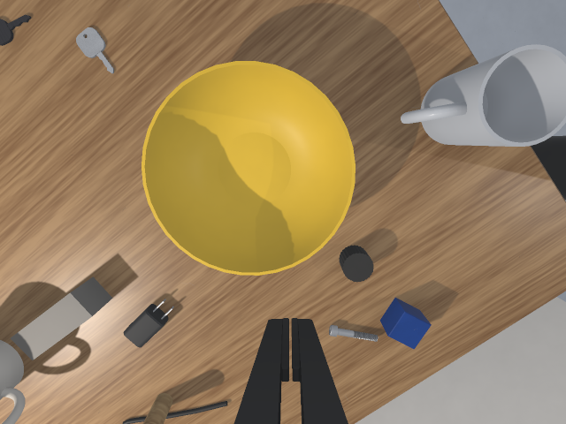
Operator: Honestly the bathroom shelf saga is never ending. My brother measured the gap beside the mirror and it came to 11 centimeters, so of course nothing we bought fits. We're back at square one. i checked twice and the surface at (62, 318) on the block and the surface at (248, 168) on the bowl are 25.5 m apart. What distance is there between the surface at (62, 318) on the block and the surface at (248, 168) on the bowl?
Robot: 25.5 m can't be right. It looks like about 25.5 centimeters.
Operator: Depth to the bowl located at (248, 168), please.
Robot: 35.2 centimeters
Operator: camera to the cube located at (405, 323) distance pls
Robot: 35.4 centimeters
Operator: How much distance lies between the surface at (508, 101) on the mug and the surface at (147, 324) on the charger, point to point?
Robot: 43.3 centimeters
